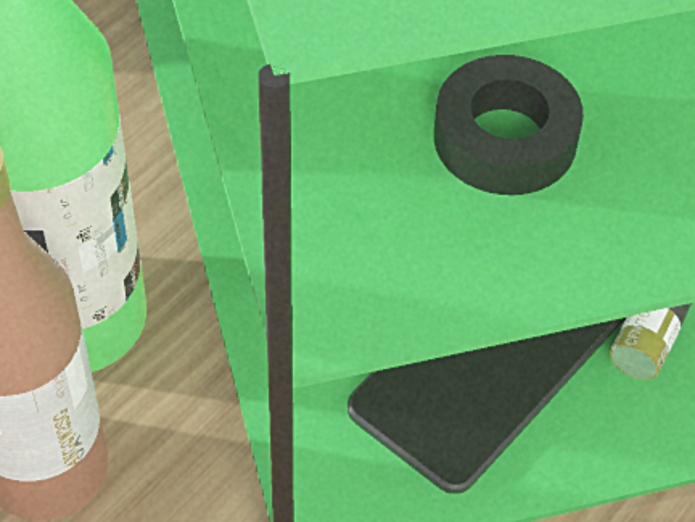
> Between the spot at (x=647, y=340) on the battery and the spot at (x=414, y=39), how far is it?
35.5 cm.
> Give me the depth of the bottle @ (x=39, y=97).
62.1 cm.
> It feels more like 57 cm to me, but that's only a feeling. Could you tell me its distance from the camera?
62.1 cm.
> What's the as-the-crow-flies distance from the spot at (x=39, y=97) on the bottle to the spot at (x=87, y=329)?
16.2 cm.
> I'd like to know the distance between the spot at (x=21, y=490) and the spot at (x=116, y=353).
9.8 cm.
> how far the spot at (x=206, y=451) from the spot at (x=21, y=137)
20.2 cm.
